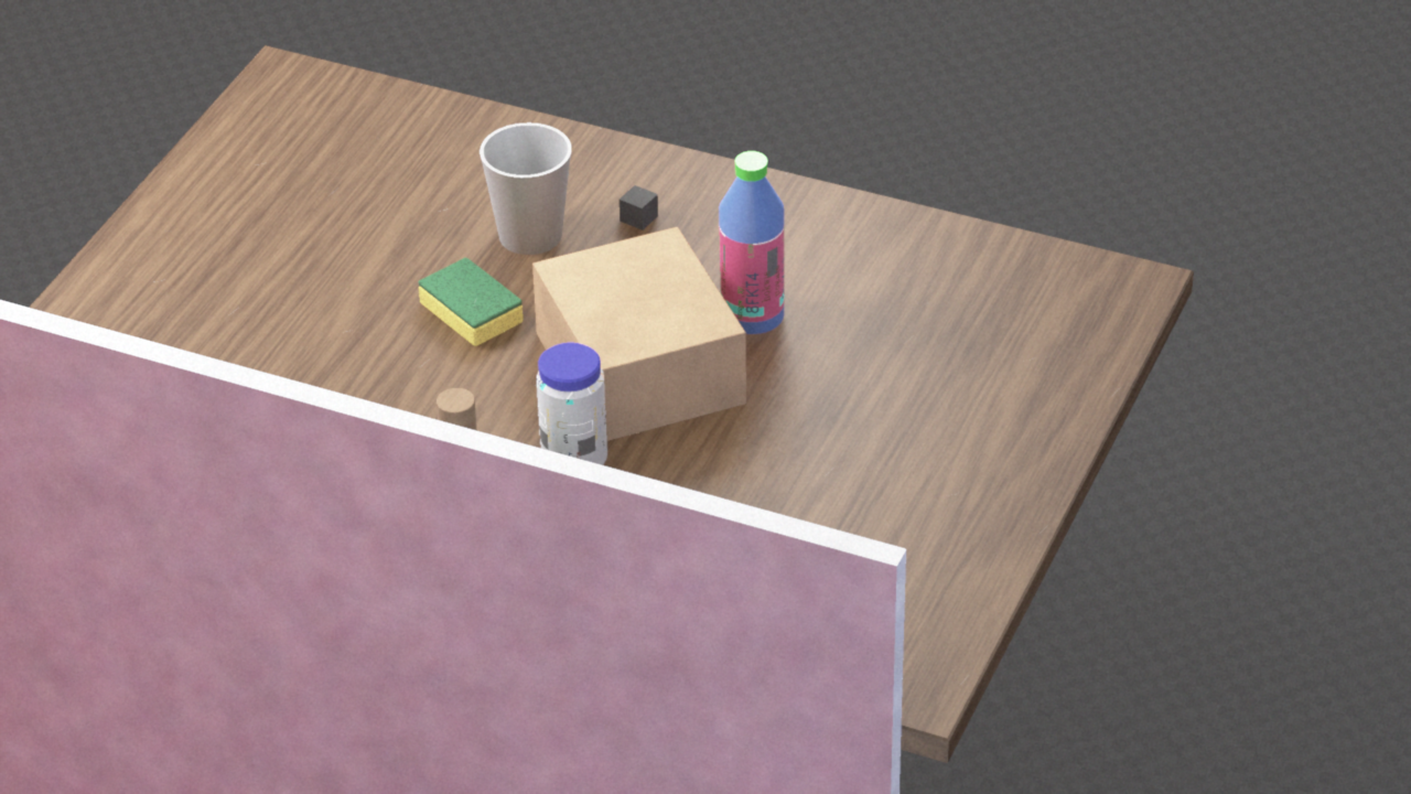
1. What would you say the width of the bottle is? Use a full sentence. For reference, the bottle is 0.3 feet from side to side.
In reality, the bottle is 0.3 feet wide.
